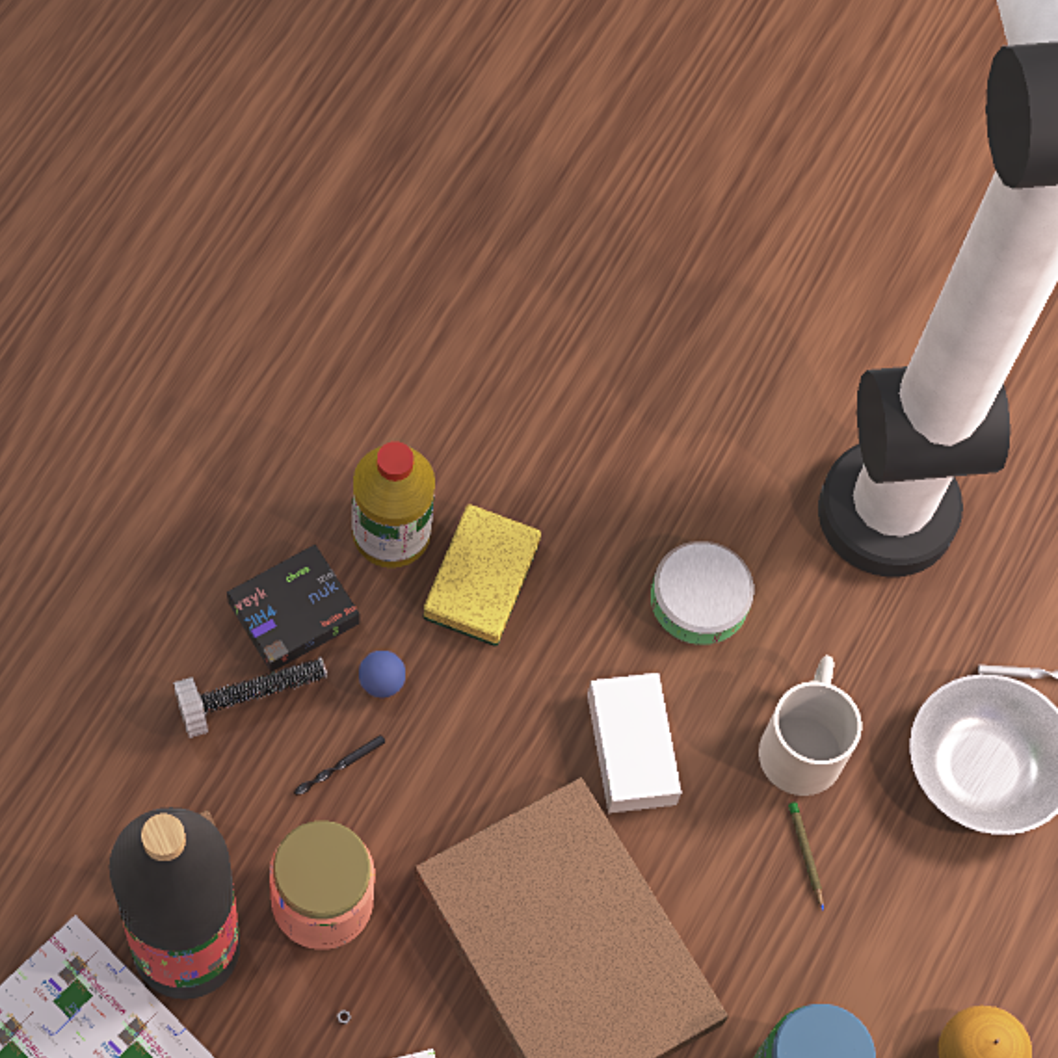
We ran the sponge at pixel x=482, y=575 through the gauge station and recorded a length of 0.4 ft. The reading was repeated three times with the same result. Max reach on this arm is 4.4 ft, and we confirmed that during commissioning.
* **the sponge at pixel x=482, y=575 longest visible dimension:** 0.4 ft.
